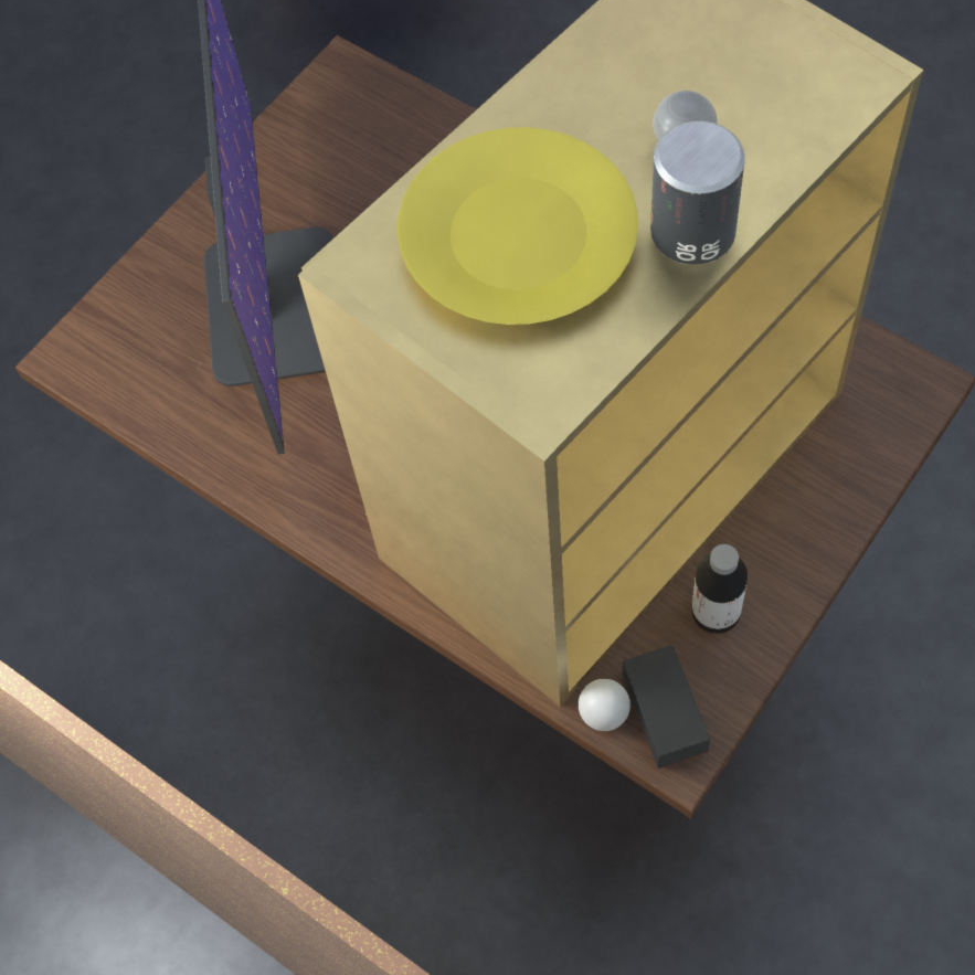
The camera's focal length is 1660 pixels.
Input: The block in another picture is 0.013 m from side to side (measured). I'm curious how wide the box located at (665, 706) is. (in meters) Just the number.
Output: 0.06
